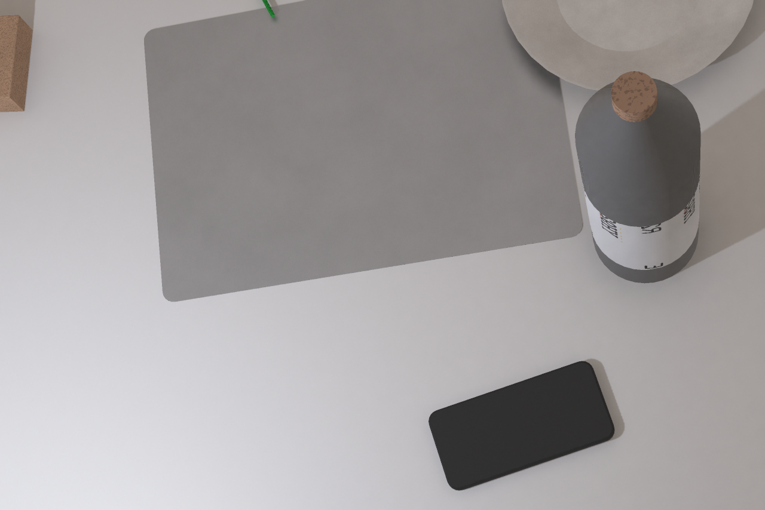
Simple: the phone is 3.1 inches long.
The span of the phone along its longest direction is 3.1 inches.
